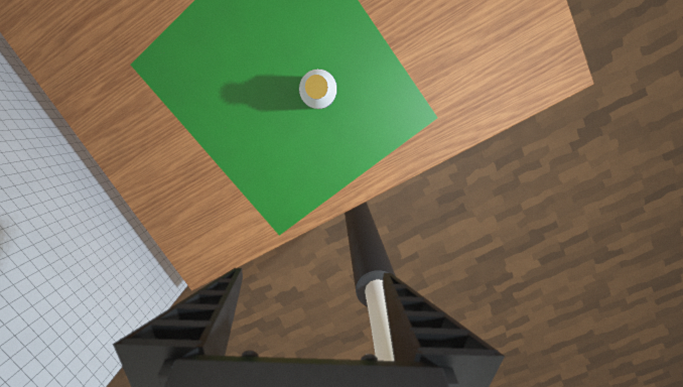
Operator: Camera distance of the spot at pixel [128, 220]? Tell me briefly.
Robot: I'd say 653mm.
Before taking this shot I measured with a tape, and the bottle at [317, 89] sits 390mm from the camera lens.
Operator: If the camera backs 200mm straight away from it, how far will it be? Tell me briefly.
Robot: It works out to 590mm.
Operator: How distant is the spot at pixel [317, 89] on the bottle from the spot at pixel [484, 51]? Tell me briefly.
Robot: It comes to 327mm.
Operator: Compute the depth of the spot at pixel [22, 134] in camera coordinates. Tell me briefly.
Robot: The depth is 513mm.
